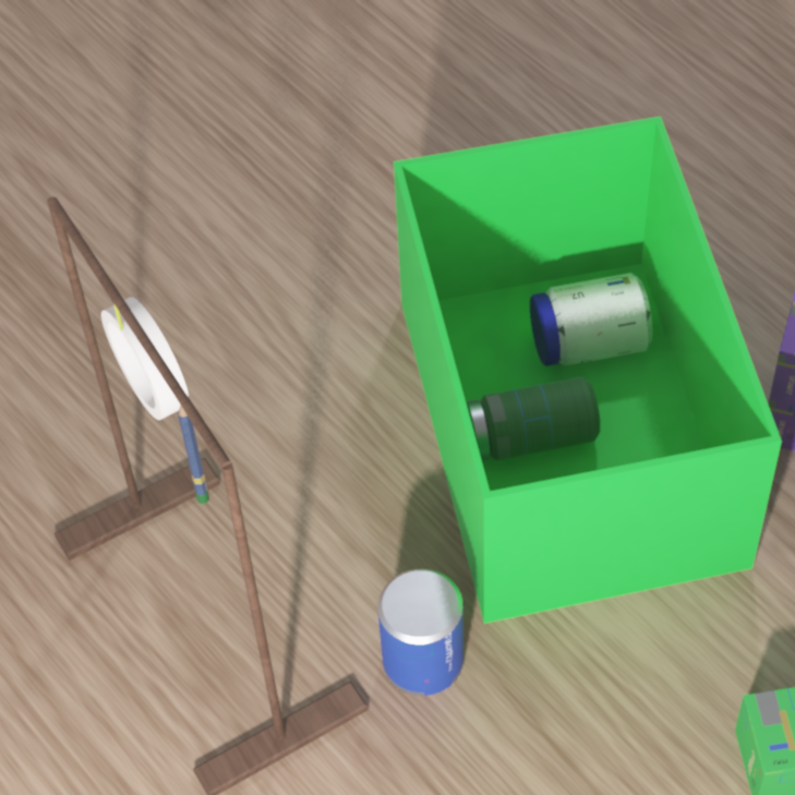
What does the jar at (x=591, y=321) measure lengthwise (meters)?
0.12 m
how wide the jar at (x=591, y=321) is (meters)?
0.08 m
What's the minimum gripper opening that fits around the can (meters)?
0.07 m
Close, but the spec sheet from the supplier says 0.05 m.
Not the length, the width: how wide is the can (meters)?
0.05 m
